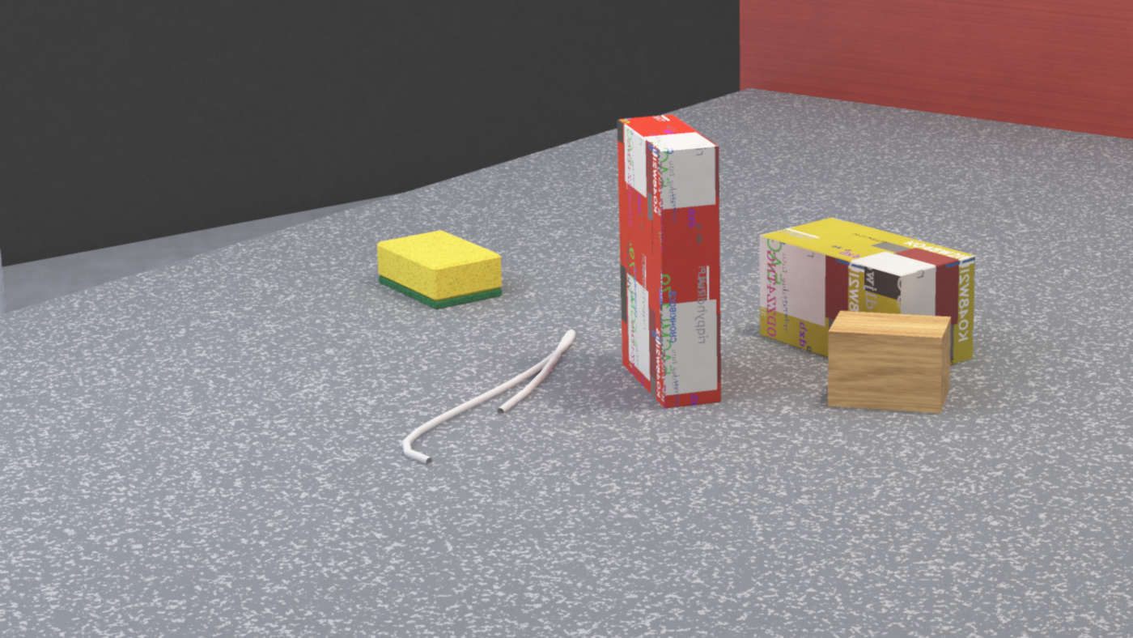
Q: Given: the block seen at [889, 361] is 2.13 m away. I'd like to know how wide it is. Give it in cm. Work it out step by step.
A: Distance ≈ 213.0 cm, as given
Endpoints: (828, 358), (949, 365)
Size in the image = √((949 − 828)² + (365 − 358)²) = 121 px
Focal length ≈ 2420 px
True size = distance × size in the image ÷ focal length = 213.0 × 121 ÷ 2420 = 10.7 cm
